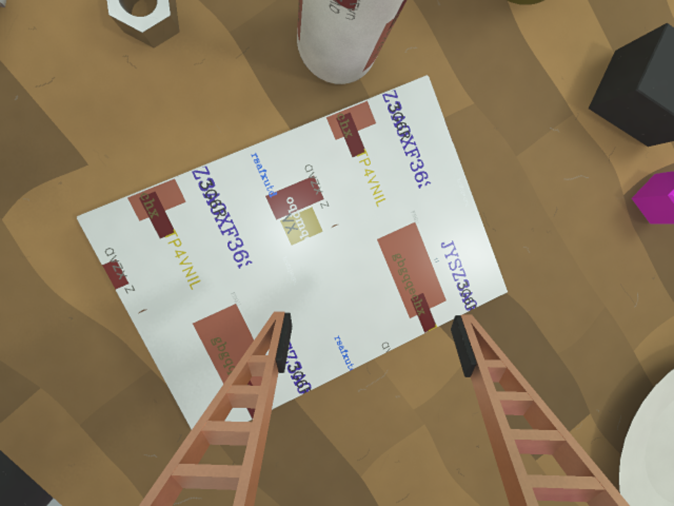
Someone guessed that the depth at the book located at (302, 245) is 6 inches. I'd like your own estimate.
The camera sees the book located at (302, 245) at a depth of 8 inches.
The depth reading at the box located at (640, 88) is 8 inches.
